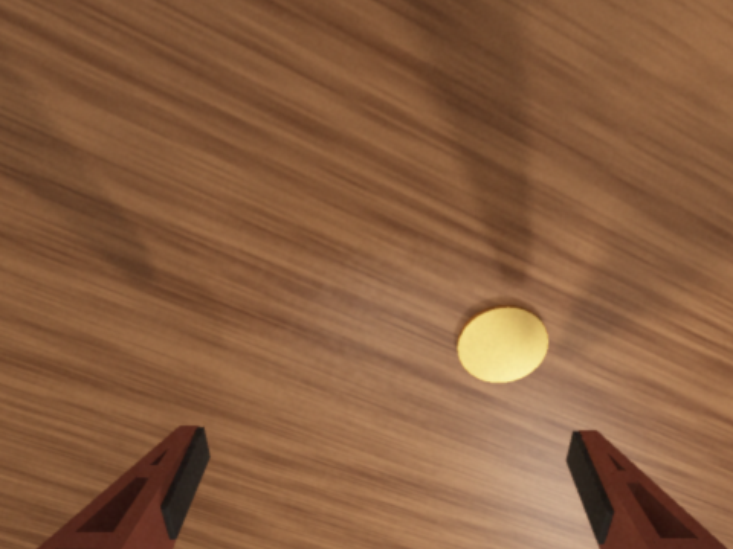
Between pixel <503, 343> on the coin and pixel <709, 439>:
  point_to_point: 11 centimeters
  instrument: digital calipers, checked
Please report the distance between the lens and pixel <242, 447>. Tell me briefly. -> 23 centimeters from the camera.
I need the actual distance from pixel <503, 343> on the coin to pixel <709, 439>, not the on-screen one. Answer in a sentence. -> No need to estimate: it's 11 centimeters.
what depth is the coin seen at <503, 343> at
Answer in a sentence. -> That's 19.6 centimeters.
